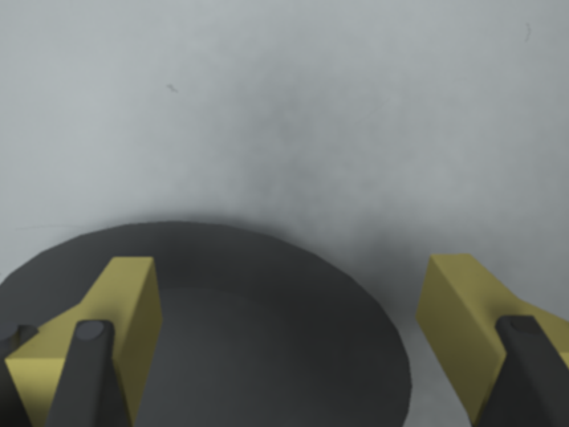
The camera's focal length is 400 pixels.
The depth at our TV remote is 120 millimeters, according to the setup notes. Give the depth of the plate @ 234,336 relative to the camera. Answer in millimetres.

Around 188 millimeters.

